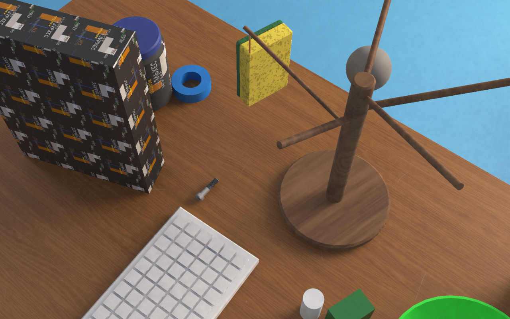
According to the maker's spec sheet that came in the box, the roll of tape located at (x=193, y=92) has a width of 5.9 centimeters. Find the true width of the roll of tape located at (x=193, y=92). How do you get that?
Actual span ≈ 5.9 cm (given)
There's nothing to calculate: the width is 5.9 cm.
